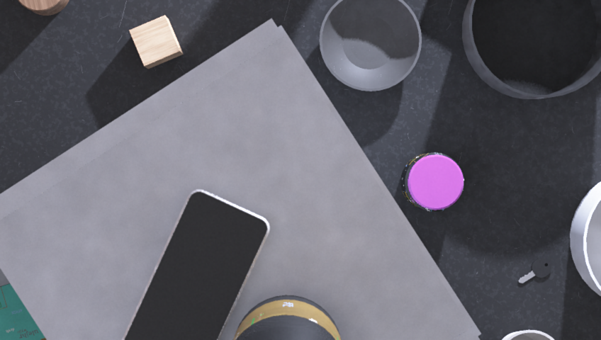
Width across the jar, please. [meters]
Something like 0.08 metres.

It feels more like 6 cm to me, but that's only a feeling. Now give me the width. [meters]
About 0.08 metres across.

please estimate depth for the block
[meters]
The camera is 1.66 metres from the block.

